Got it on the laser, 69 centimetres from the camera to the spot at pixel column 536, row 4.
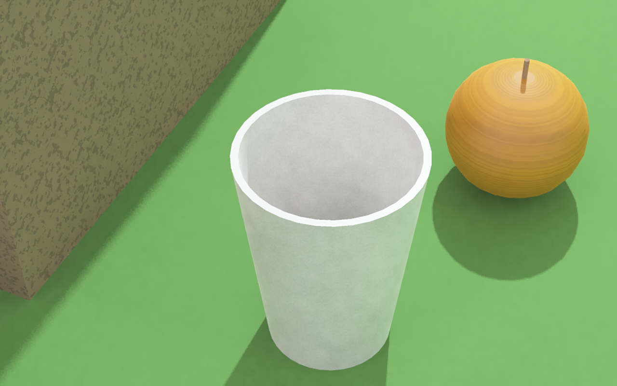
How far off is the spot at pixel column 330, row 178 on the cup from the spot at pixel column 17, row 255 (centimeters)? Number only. 14
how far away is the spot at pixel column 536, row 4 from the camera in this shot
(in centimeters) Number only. 69
